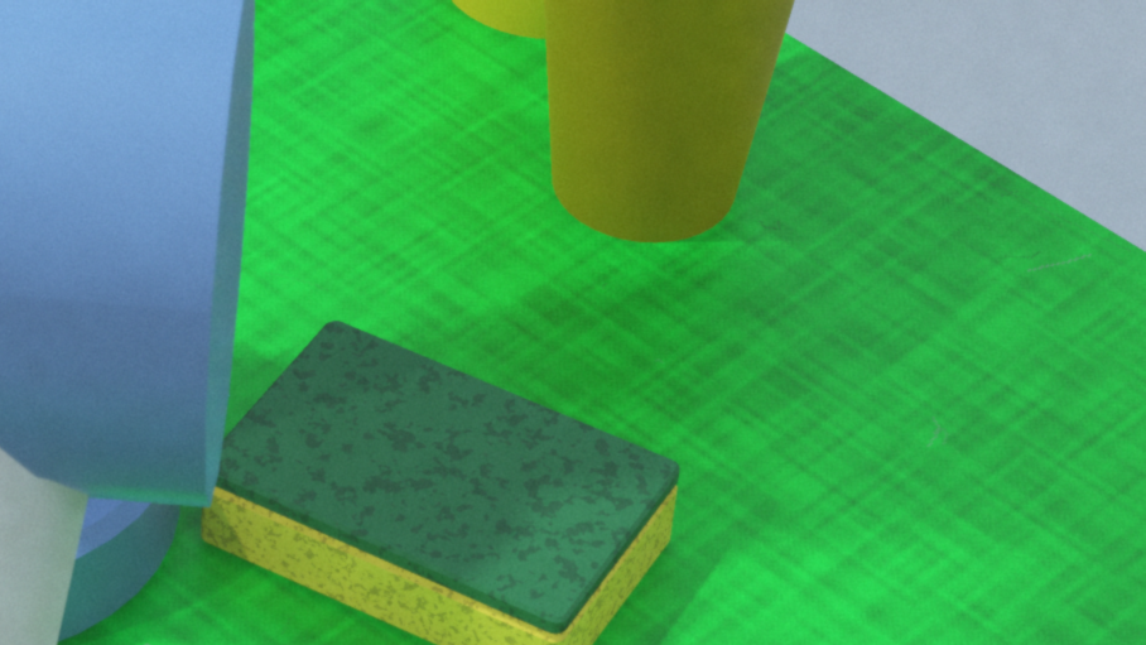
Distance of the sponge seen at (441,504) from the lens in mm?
1031

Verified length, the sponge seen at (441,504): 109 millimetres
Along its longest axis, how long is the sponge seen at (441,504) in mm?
109

